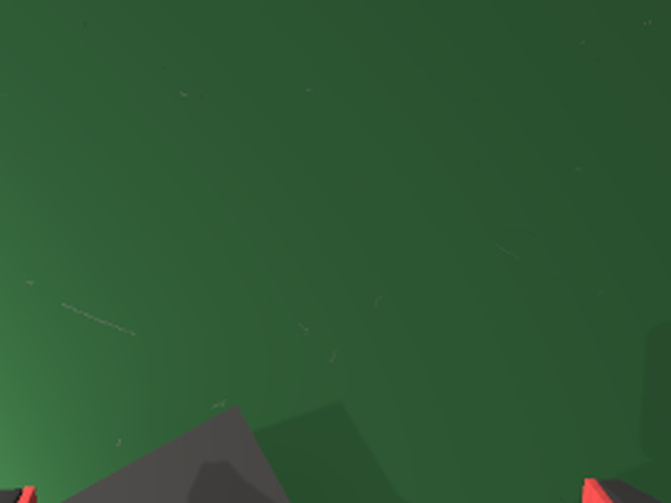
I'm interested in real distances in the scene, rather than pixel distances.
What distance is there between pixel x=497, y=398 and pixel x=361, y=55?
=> About 12.3cm, straight-line.
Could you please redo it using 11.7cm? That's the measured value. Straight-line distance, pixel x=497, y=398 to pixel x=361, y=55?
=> No need to estimate: it's 11.7cm.
